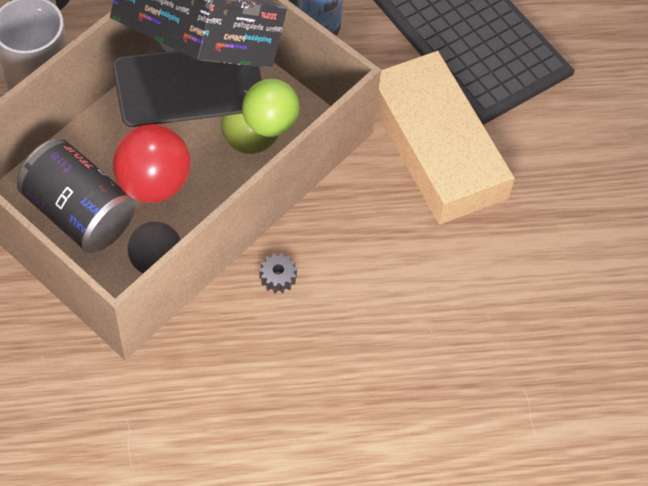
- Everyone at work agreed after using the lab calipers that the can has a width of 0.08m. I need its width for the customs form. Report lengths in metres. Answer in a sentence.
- The stated value is 0.08m.
